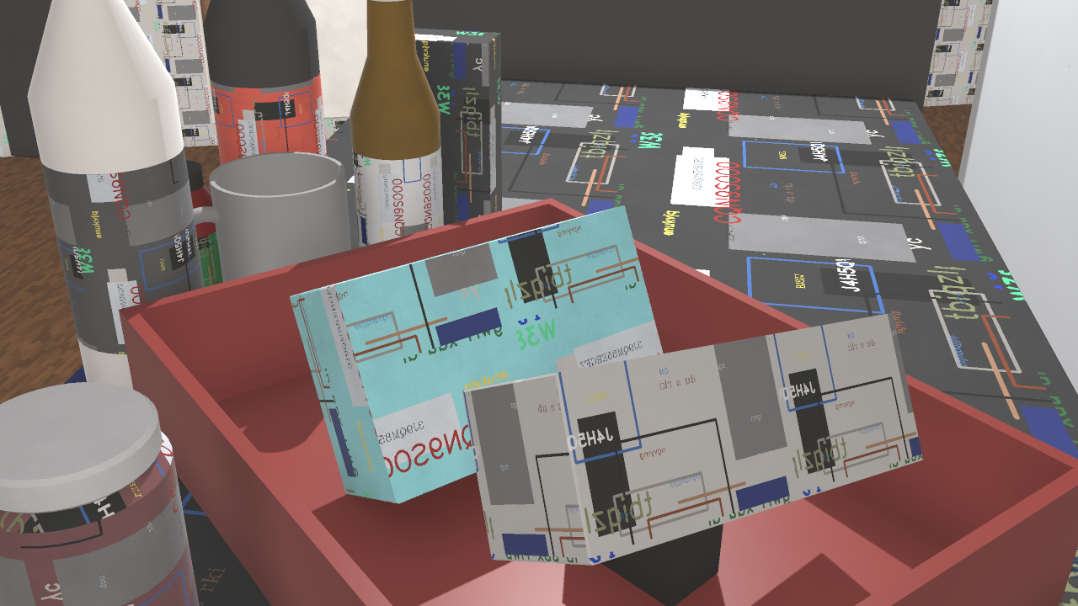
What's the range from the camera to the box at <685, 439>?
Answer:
408 mm
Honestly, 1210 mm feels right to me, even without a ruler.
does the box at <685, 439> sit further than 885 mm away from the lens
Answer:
Nope
